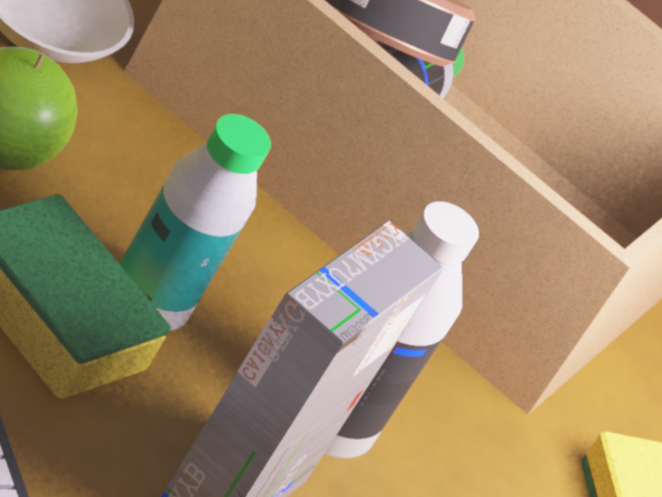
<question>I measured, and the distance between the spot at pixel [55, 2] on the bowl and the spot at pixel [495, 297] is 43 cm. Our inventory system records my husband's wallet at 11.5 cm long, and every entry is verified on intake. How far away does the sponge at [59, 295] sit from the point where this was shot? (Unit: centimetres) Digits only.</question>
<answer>251</answer>
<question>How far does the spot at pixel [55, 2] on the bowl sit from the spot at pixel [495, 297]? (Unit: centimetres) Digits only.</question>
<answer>43</answer>
